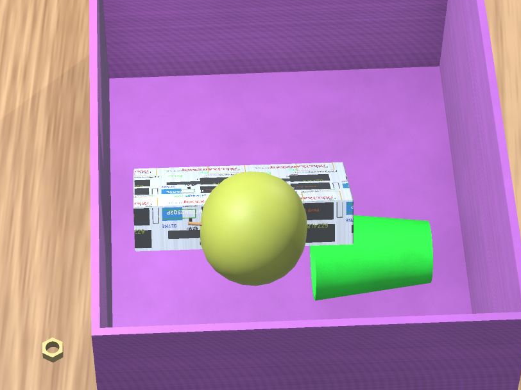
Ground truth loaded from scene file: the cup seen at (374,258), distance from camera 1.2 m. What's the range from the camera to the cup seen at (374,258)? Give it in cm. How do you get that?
Distance from the camera ≈ 120.0 cm (your figure)
So the depth is 120.0 cm.
